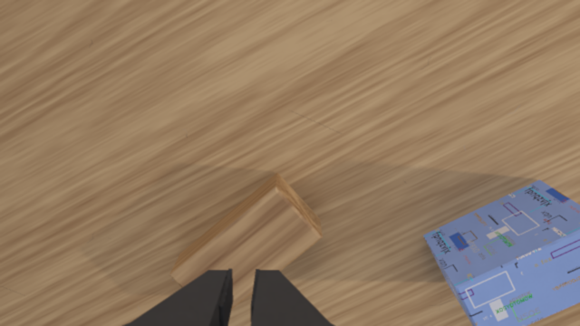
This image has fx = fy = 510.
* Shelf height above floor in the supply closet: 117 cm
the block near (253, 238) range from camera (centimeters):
24
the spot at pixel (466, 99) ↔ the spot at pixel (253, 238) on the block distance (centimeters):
13
